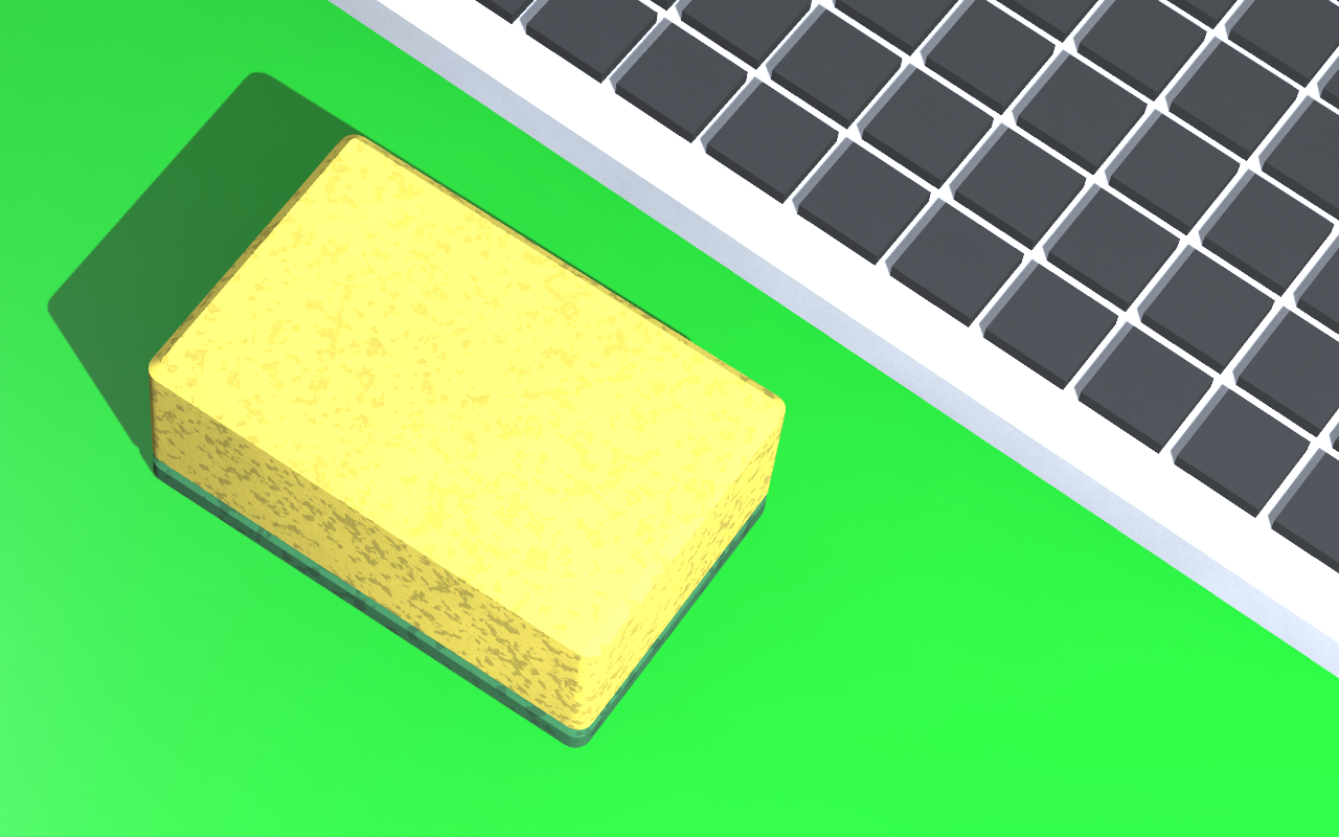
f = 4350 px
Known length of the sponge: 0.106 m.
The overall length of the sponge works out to 0.106 m.
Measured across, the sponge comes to 0.075 m.
